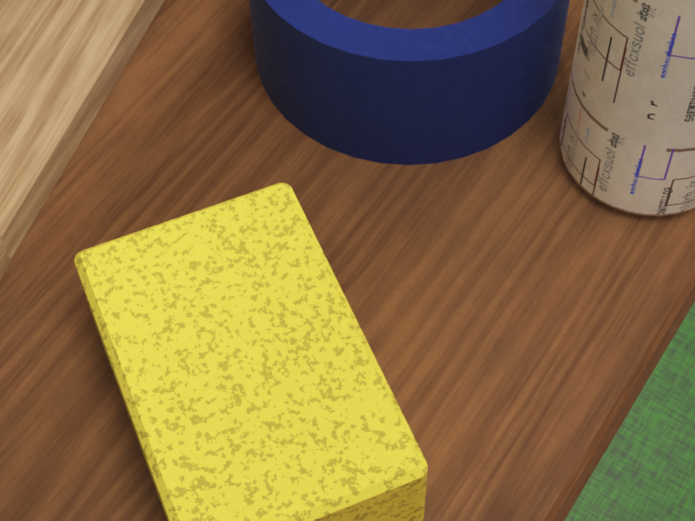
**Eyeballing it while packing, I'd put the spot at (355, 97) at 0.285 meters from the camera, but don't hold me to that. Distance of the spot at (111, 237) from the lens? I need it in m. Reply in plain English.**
The camera is 0.41 m from the spot at (111, 237).

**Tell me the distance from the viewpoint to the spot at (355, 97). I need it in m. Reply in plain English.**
It's roughly 0.401 m from the lens.

